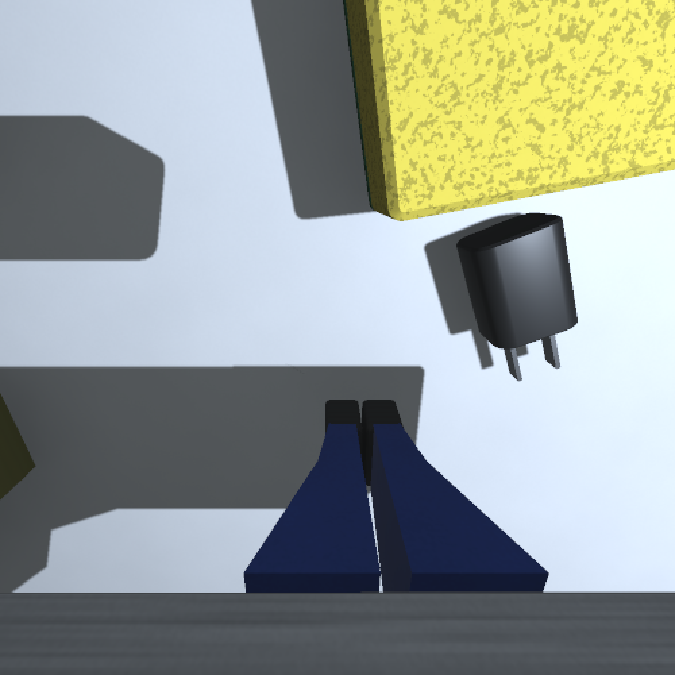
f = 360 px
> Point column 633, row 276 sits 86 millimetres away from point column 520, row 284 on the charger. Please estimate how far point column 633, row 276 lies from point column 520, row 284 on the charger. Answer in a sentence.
No need to estimate: it's 86 millimetres.
